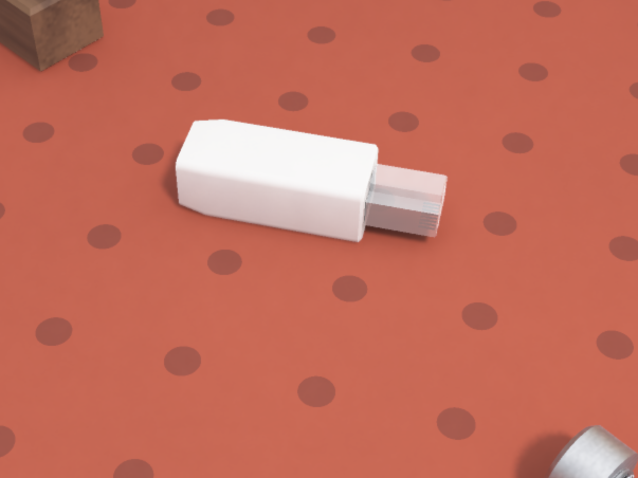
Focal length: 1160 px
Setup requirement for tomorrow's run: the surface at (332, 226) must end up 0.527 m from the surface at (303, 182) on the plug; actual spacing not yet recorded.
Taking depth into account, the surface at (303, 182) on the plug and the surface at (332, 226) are 0.012 m apart.
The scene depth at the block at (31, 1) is 0.266 m.
